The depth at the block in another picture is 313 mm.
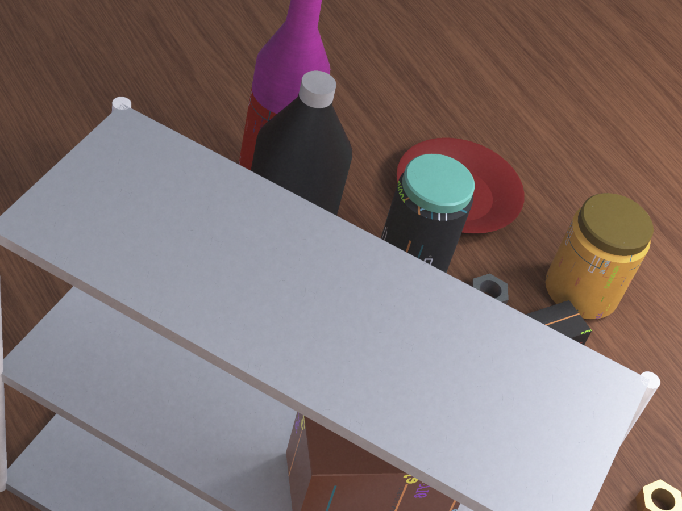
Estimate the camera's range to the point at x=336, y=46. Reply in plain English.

I'd estimate 1604 mm.

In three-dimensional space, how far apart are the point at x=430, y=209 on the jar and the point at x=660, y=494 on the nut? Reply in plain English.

The distance is about 359 mm.

